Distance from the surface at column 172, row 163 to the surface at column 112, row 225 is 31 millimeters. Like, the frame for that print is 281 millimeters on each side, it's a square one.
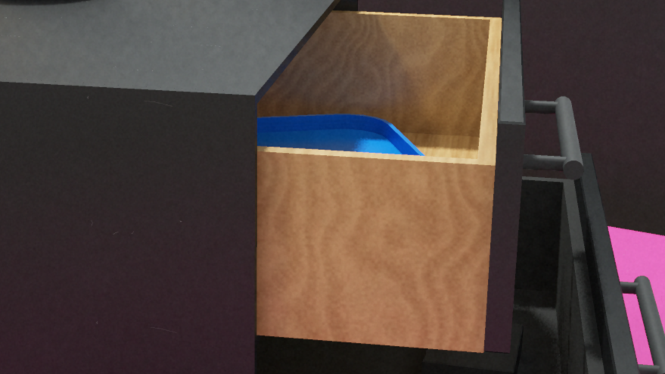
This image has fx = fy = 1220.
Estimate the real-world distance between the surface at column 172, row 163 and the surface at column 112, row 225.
31 millimeters

